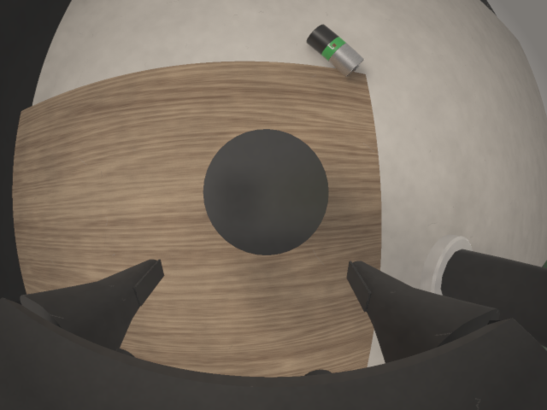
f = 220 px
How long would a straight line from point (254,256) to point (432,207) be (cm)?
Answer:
19.6
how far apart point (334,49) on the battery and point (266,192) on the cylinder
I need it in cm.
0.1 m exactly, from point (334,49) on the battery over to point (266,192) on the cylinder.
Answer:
10
